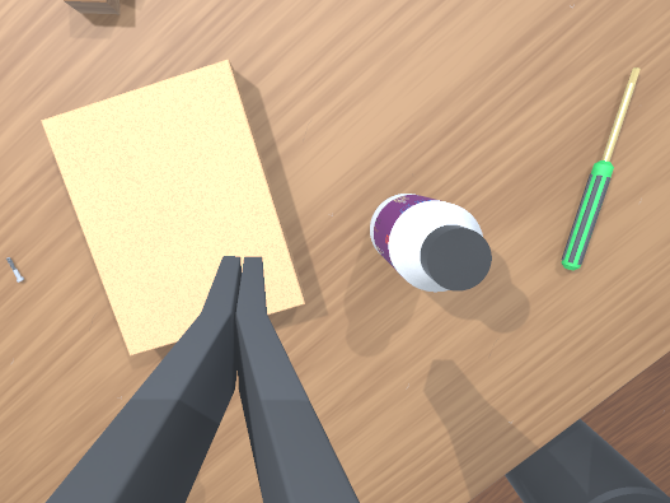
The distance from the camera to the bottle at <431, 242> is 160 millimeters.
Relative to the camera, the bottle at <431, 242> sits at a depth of 160 millimeters.
